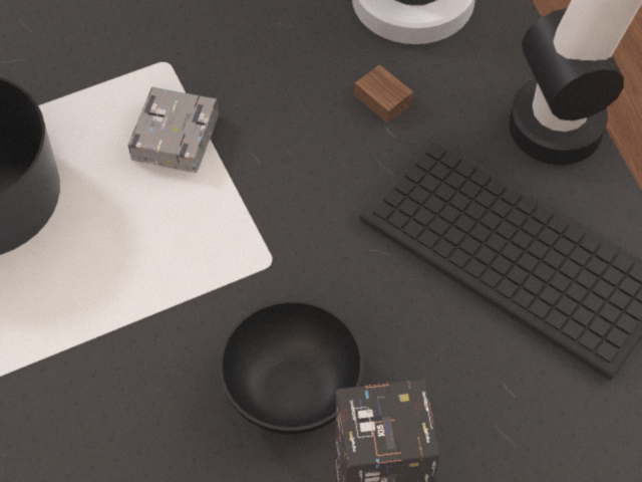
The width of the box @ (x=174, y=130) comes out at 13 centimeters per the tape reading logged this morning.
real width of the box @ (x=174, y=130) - 13 centimeters.
